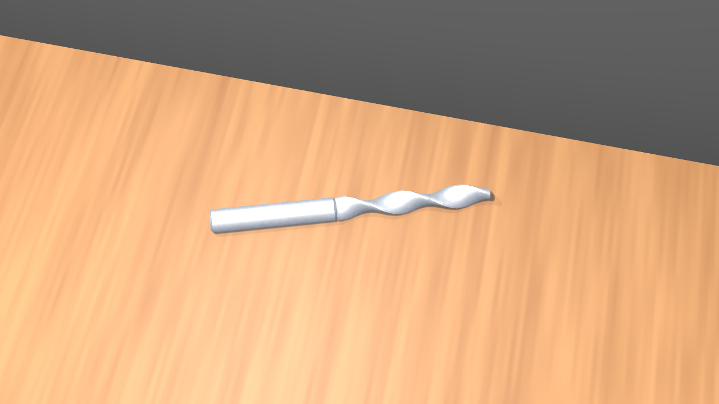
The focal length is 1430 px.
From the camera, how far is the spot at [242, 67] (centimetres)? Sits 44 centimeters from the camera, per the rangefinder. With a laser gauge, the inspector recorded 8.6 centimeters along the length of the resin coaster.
44 centimeters

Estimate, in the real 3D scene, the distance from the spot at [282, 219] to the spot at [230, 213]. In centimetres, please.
1.5 centimeters

